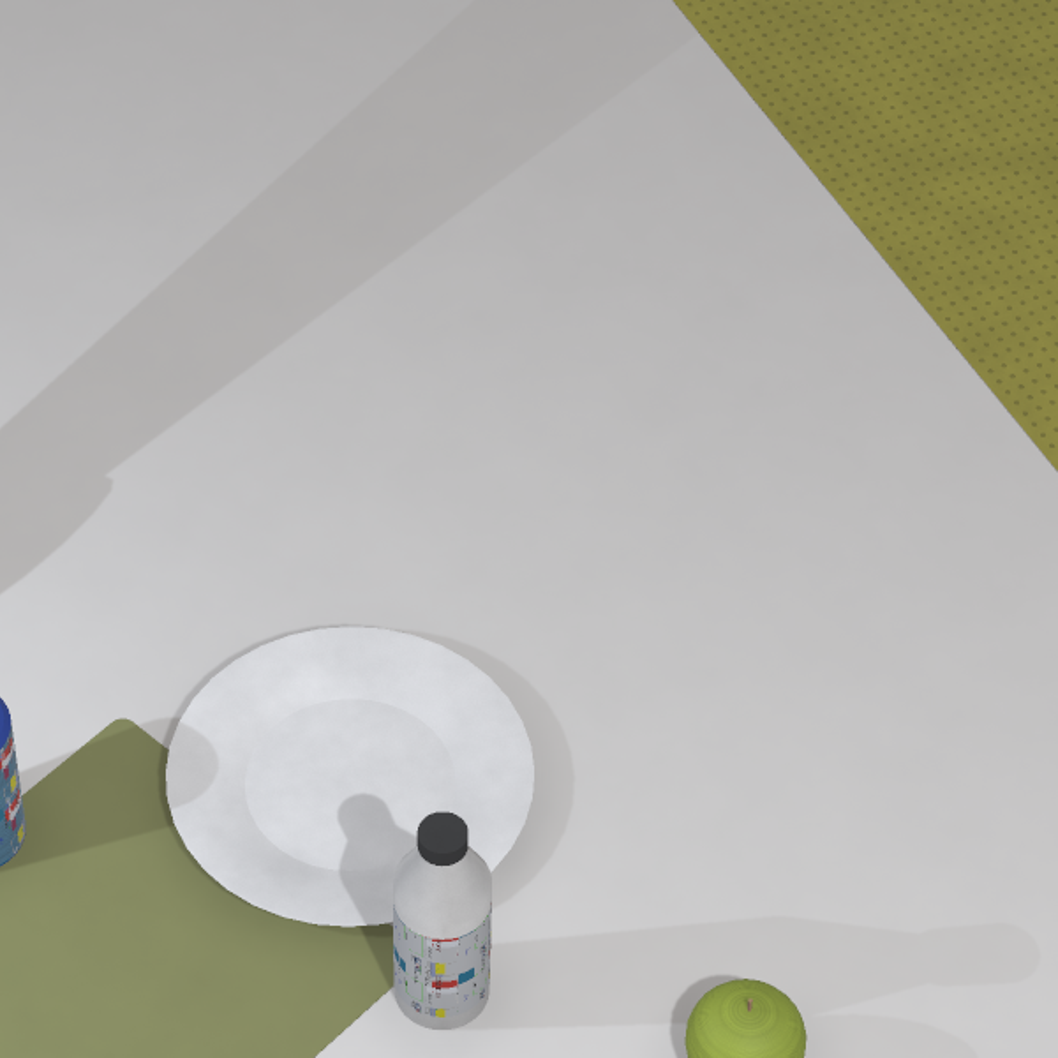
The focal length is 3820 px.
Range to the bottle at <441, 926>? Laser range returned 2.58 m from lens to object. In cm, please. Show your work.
Depth: about 258.0 cm (given)
Answer: 258.0 cm
